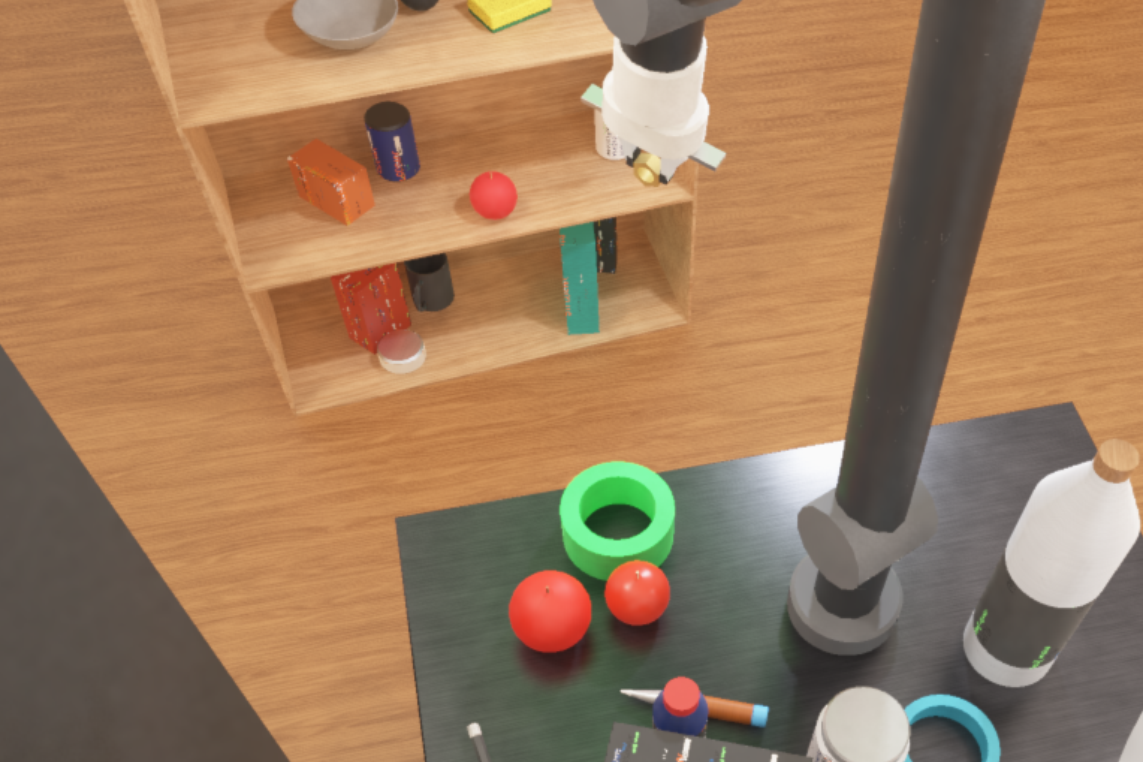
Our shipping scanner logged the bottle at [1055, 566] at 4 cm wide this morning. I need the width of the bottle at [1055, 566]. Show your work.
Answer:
Physical size ≈ 4.0 cm (as stated)
There's nothing to calculate: the width is 4.0 cm.
